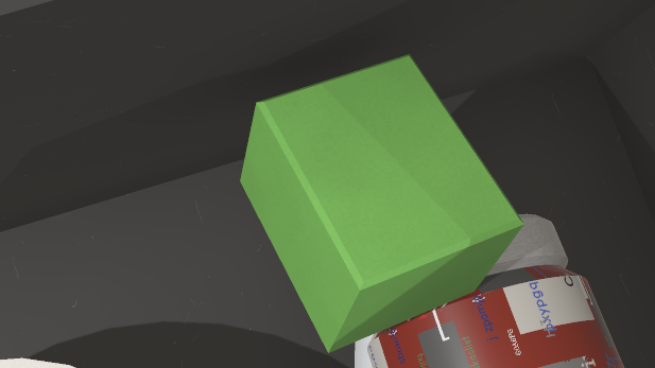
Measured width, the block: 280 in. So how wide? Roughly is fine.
That 280 in doesn't fit this picture. I'd estimate 2 in.
